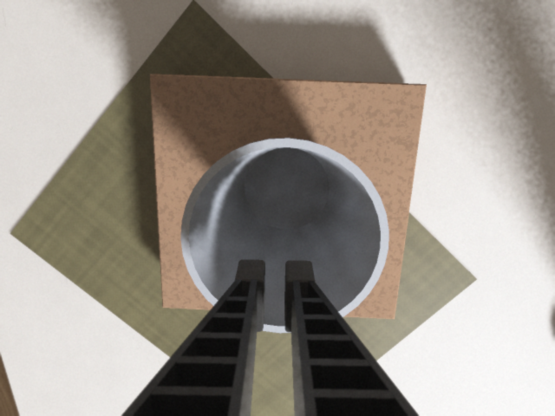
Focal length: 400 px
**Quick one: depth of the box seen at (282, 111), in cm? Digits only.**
21.7

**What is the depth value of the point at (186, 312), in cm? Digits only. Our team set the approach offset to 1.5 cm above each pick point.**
29.8

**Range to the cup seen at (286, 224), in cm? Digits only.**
23.1

